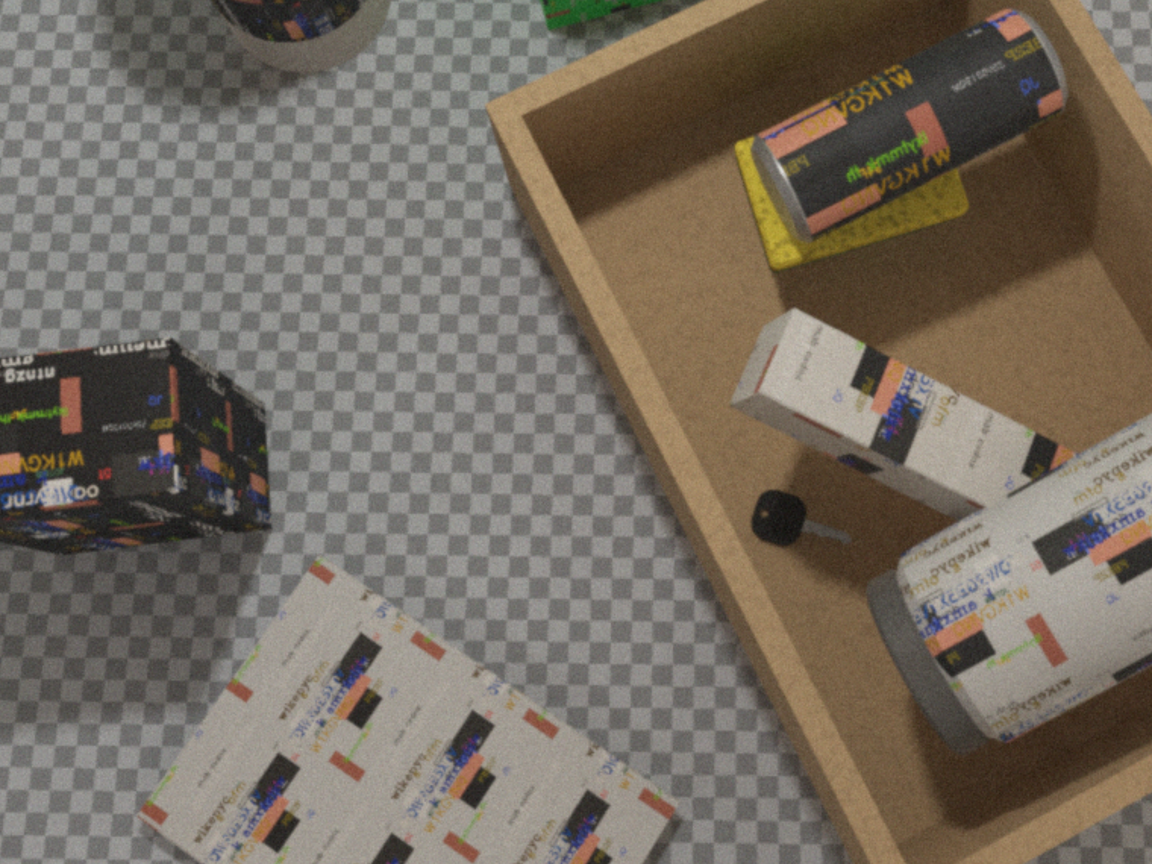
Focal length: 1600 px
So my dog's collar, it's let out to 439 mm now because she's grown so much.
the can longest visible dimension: 137 mm.
